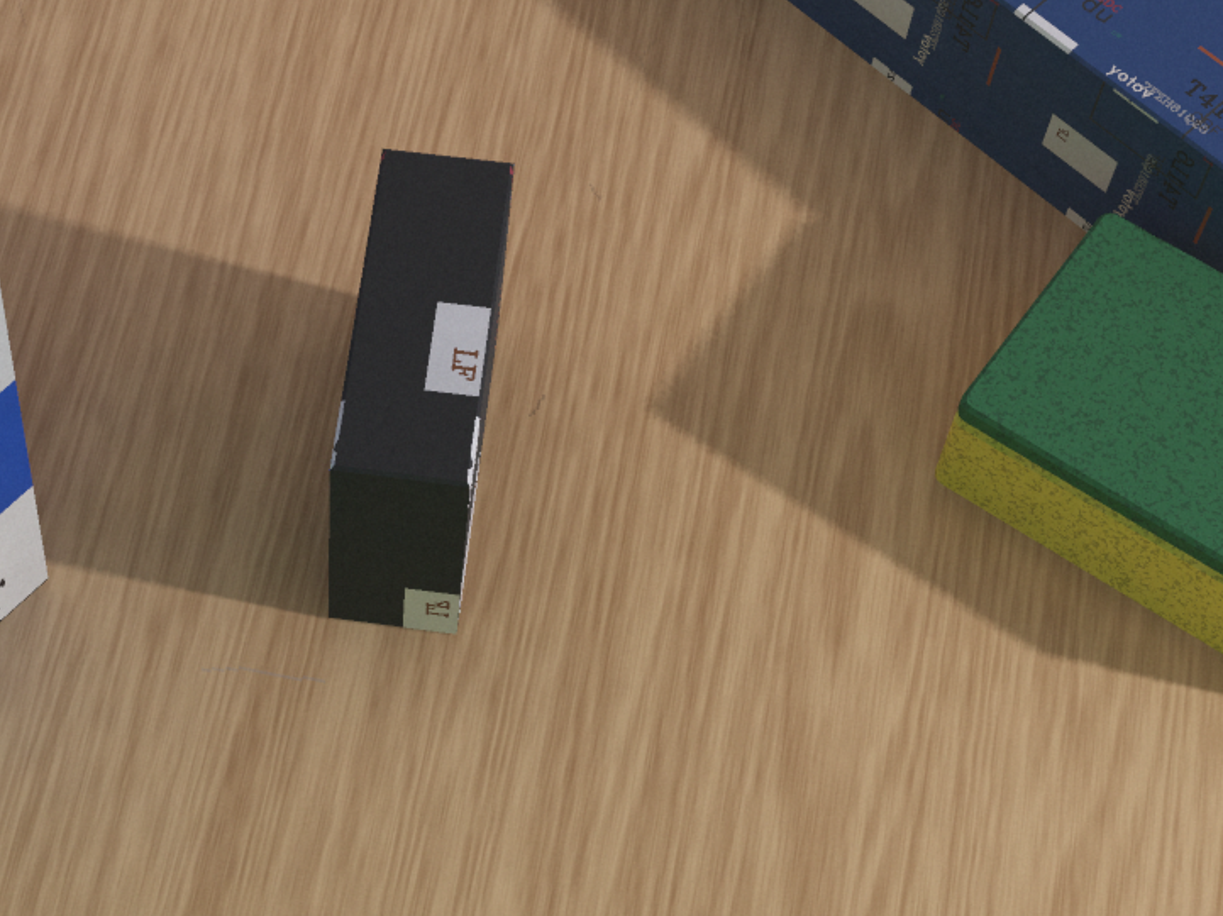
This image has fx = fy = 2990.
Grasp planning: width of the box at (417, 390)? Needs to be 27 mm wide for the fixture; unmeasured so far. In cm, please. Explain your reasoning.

Depth ≈ 61.8 cm
Opposite edges: (343, 379), (486, 399)
Span in the image = √((486 - 343)² + (399 - 379)²) = 144 px
Physical span = depth · span in the image / focal length = 61.8 · 144 / 2990 = 3.0 cm
